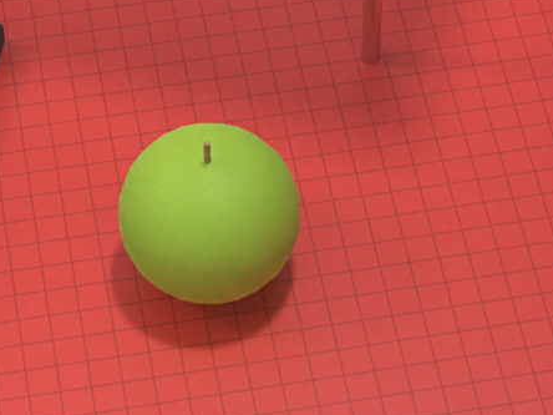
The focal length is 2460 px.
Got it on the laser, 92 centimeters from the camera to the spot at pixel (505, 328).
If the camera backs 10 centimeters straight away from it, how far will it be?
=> 102 centimeters
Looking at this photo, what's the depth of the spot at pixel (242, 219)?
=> 88.3 centimeters
